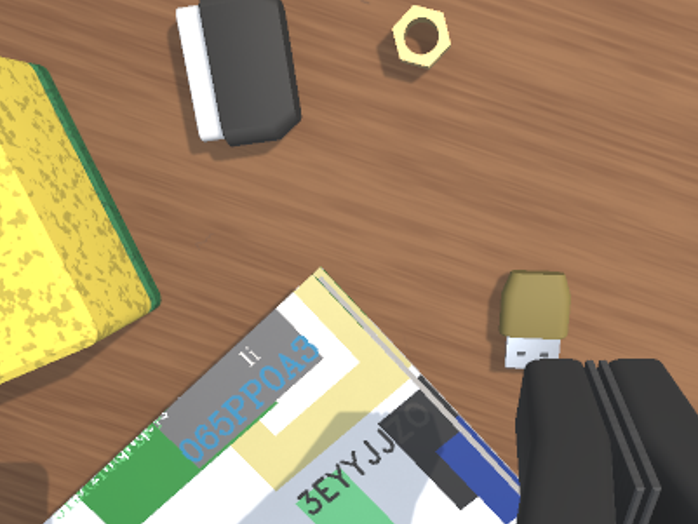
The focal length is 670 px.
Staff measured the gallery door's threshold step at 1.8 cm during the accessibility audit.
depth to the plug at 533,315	17.2 cm
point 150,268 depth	19.3 cm
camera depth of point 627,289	17.5 cm
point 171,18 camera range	18 cm
